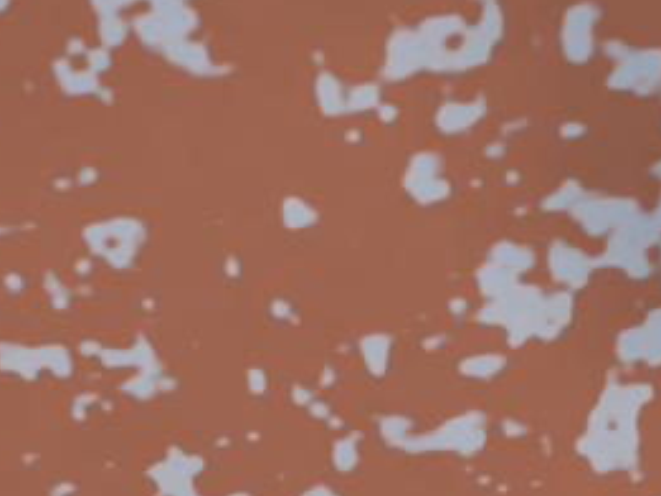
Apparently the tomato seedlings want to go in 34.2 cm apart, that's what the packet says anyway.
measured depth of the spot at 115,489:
13.4 cm
